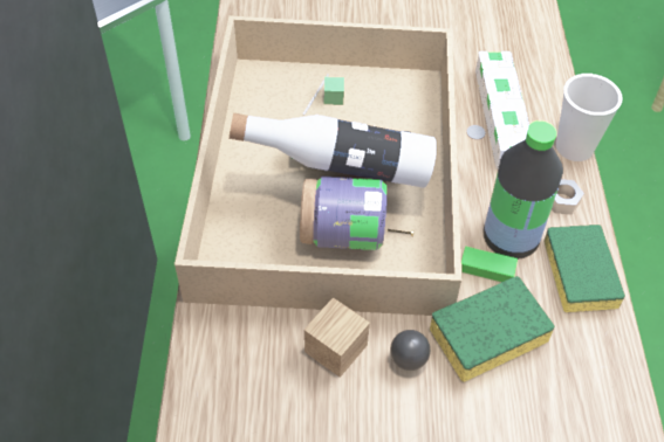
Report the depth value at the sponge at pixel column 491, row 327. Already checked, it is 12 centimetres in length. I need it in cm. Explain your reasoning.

True span ≈ 12.0 cm (given)
Edges: (443, 349), (539, 304)
Apparent span = sqrt((539 - 443)^2 + (349 - 304)^2) = 106 px
Focal length ≈ 860 px
Distance = focal length * true span / apparent span = 860 * 12.0 / 106 = 97.4 cm
